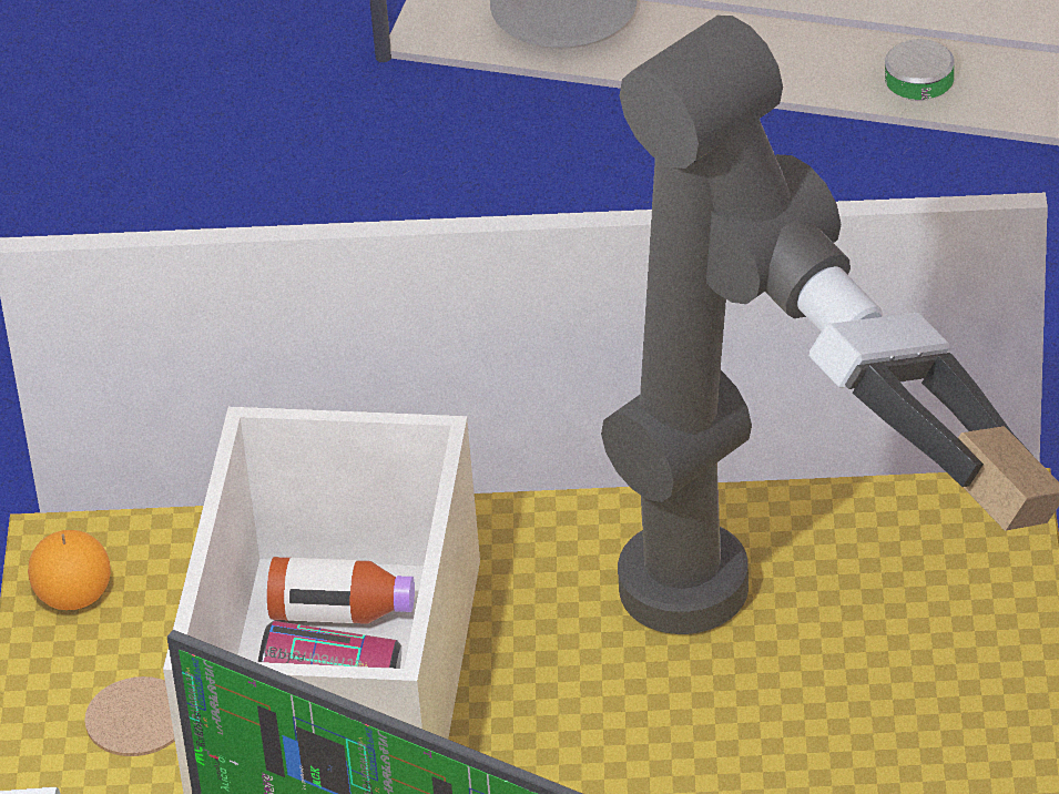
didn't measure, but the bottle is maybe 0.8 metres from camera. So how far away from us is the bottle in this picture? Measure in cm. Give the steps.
True span: about 5.2 cm
Opposite edges: (339, 622), (342, 560)
Span in pixels = sqrt((342 - 339)^2 + (622 - 560)^2) = 62 px
Focal length: about 4390 px
Distance = focal length * true span / span in pixels = 4390 * 5.2 / 62 = 368.2 cm
